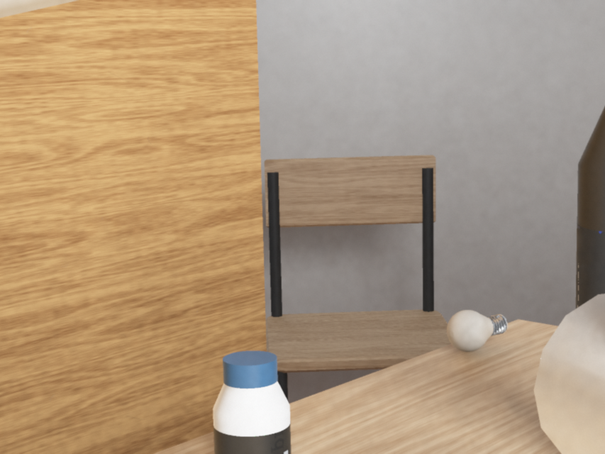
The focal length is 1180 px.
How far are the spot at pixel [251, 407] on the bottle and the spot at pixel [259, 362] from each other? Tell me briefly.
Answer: Somewhere around 0.024 metres.
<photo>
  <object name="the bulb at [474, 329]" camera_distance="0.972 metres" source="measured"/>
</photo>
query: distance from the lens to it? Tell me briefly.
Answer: Using the given value, 0.972 metres.
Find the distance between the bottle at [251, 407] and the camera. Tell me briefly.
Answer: 0.637 metres.
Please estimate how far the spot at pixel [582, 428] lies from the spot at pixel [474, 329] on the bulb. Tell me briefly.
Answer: 0.499 metres
